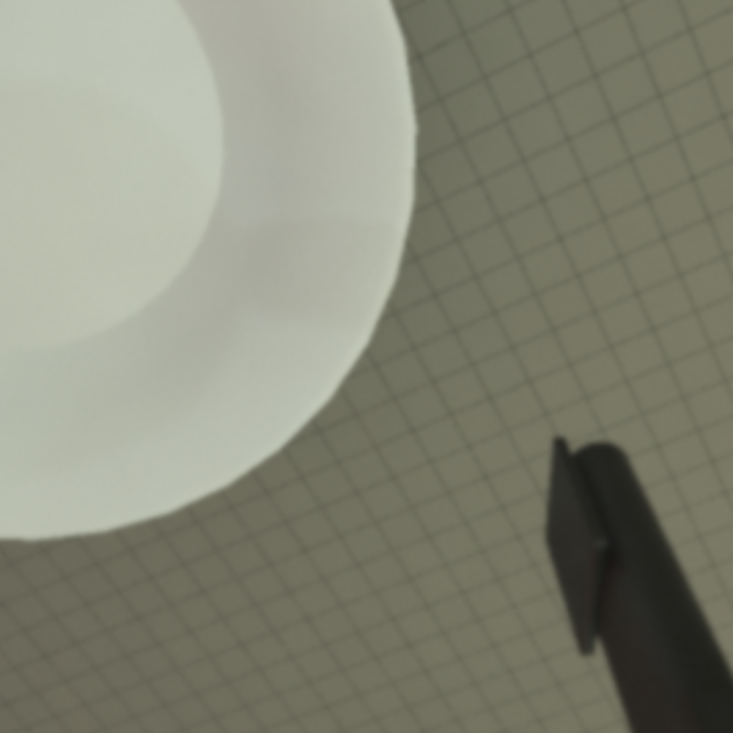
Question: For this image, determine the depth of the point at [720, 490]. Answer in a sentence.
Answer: The range from the camera to the point at [720, 490] is 25.9 centimeters.

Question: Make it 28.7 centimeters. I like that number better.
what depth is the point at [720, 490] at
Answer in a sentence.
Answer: Seen from the camera, the point at [720, 490] lies at a depth of 25.9 centimeters.

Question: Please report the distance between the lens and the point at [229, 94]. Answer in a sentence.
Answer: The z-distance from the camera to the point at [229, 94] is 19.9 centimeters.

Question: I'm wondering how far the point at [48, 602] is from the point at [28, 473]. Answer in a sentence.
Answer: Measured in 3D, the distance from the point at [28, 473] to the point at [48, 602] is 6 centimeters.

